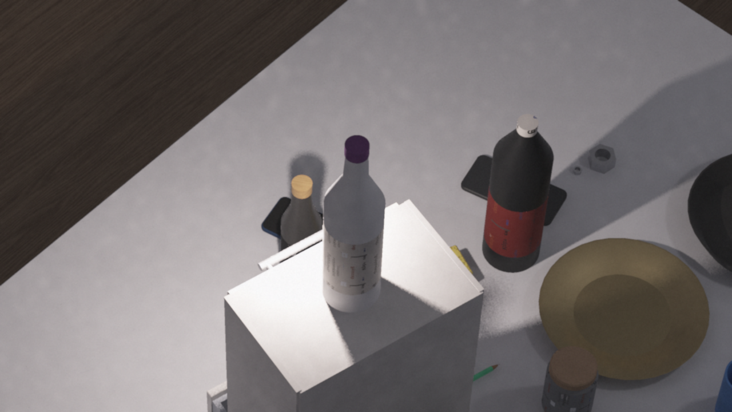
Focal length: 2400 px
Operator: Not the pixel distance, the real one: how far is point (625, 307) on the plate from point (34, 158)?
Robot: About 1.55 m.
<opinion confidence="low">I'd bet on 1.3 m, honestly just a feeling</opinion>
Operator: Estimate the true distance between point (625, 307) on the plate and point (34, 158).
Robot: About 1.55 m.
